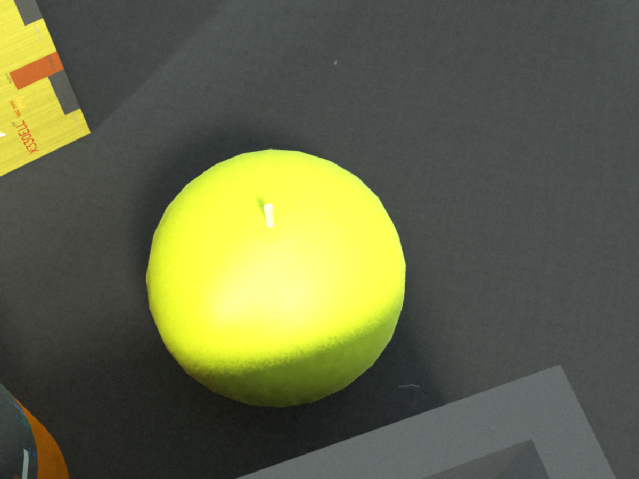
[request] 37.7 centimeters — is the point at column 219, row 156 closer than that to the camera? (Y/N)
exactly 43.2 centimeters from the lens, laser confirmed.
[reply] N.
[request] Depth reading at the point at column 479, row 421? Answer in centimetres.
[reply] About 23.8 centimeters.
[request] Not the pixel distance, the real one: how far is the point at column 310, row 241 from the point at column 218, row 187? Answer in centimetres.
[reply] About 4 centimeters.
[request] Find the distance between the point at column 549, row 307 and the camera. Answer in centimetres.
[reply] About 39.8 centimeters.
